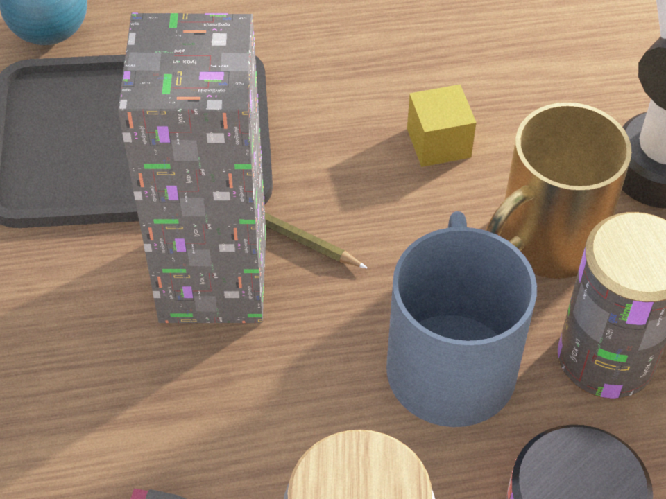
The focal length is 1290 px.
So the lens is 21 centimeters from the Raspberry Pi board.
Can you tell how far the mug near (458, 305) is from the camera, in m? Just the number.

0.865

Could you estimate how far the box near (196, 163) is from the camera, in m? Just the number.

0.739

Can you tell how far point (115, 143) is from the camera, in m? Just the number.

0.966

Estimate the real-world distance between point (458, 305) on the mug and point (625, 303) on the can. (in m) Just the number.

0.143

